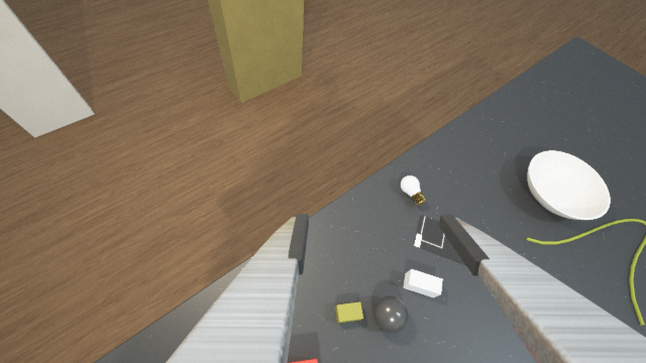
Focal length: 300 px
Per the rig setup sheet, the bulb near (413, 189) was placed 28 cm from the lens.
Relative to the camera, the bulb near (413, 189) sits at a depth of 28 cm.
